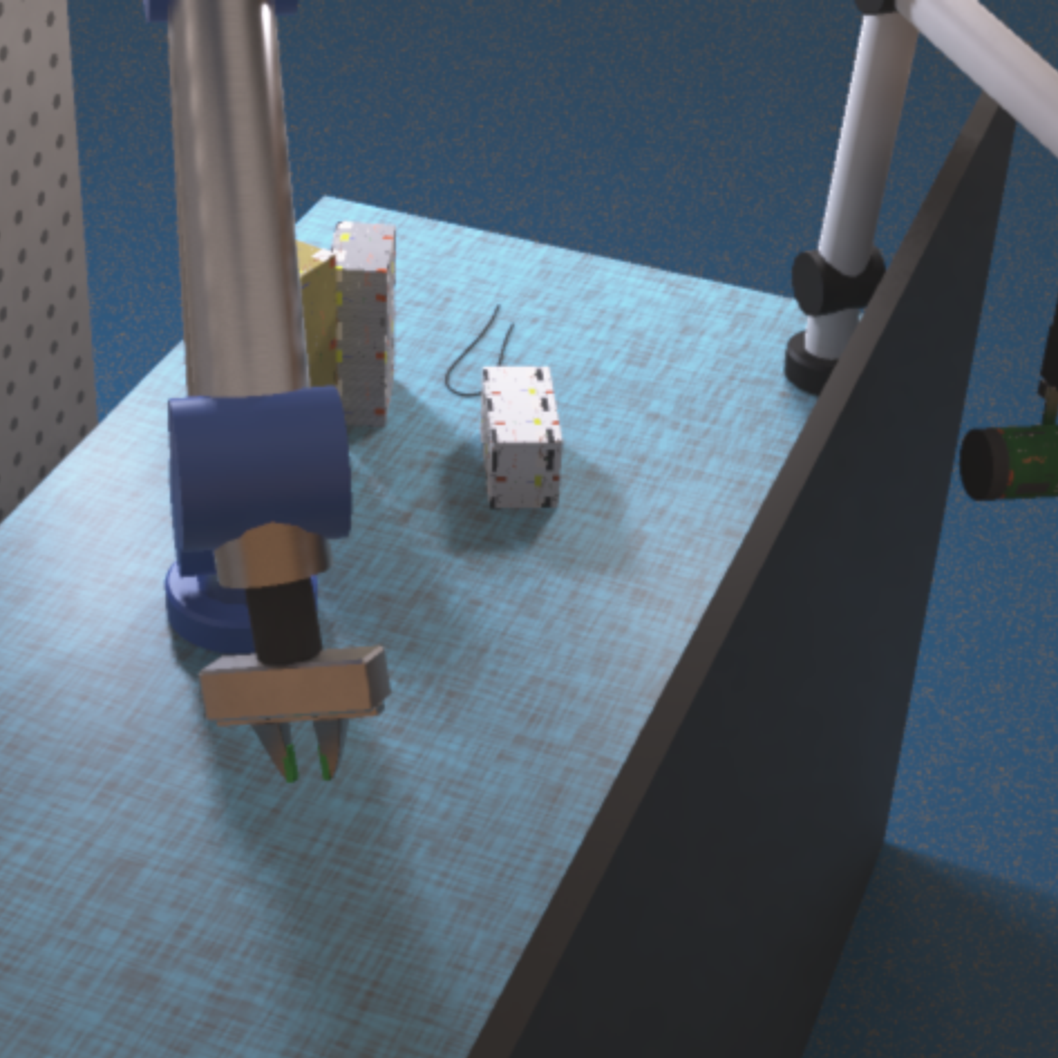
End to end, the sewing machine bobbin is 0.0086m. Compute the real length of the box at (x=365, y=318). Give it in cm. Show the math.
Distance from the camera ≈ 223.0 cm
Edges: (362, 224), (362, 426)
Span in pixels = 426 - 224 = 202 px
Focal length ≈ 2340 px
Physical span = distance from the camera × span in pixels / focal length = 223.0 × 202 / 2340 = 19.3 cm
